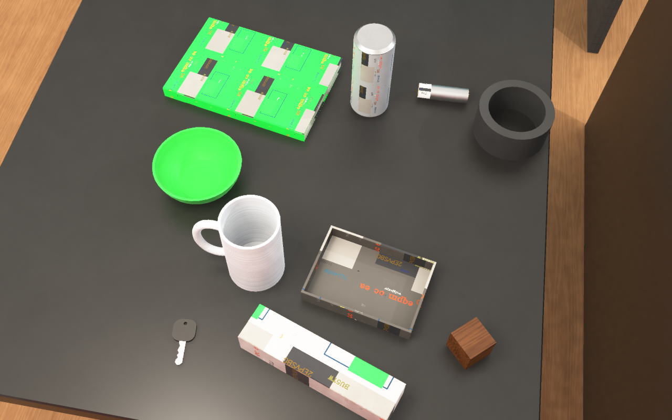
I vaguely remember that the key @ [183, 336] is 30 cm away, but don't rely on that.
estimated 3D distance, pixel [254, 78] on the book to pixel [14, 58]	127 cm
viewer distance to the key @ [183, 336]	86 cm
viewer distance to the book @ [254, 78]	104 cm
